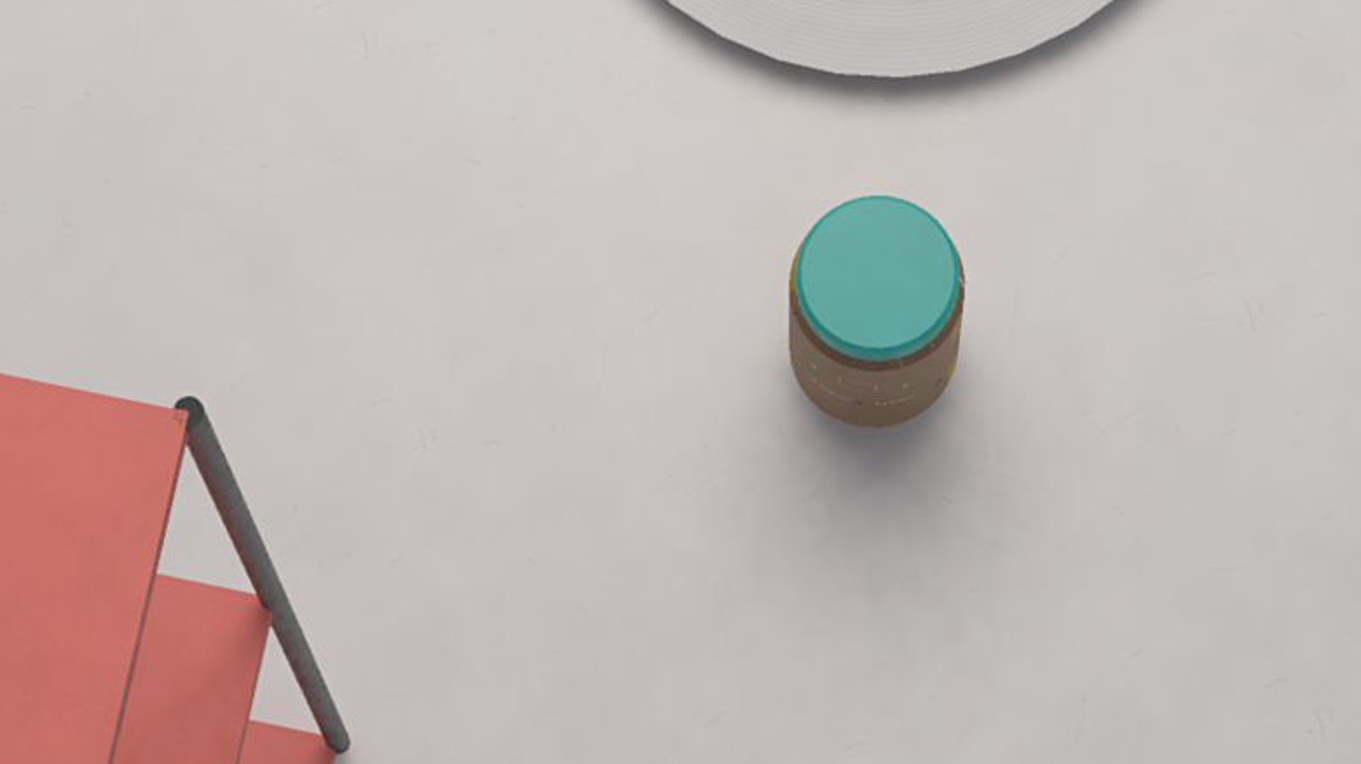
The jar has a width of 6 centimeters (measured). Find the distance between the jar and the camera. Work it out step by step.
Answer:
Physical size = 6.0 cm, as given
Edge pixels: (789, 311), (962, 311)
Apparent size = 962 - 789 = 173 px
Focal length ≈ 6430 px
Depth = focal length · physical size / apparent size = 6430 · 6.0 / 173 = 223.0 cm
